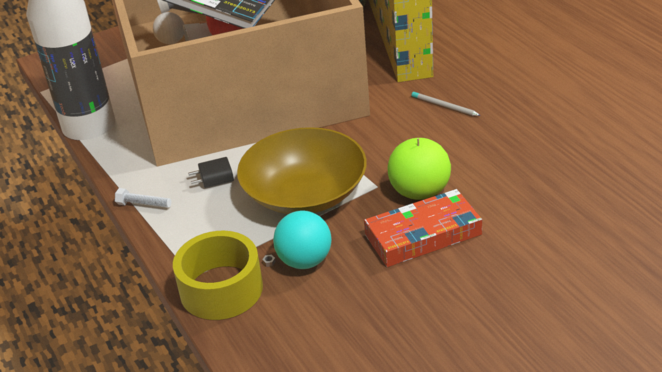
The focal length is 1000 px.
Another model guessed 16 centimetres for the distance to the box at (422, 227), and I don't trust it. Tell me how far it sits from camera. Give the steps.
Physical size ≈ 12.8 cm
Edges: (372, 244), (474, 210)
Size in the image = √((474 - 372)² + (244 - 210)²) = 108 px
Depth = focal length · physical size / size in the image = 1000 · 12.8 / 108 = 118.5 cm
